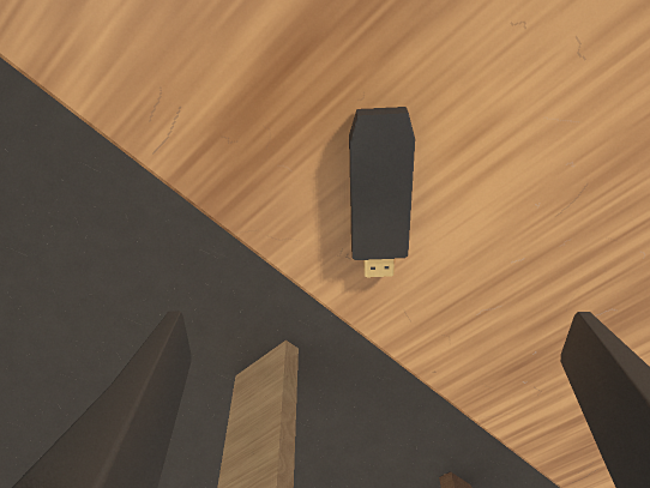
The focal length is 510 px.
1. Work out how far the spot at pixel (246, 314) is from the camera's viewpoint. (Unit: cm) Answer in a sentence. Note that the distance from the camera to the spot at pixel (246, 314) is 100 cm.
The spot at pixel (246, 314) is at a depth of 100 cm.
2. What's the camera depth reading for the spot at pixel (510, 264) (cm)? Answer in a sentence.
The z-distance from the camera to the spot at pixel (510, 264) is 11 cm.
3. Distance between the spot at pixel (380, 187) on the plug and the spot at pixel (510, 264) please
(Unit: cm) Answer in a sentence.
Taking depth into account, the spot at pixel (380, 187) on the plug and the spot at pixel (510, 264) are 3.7 cm apart.
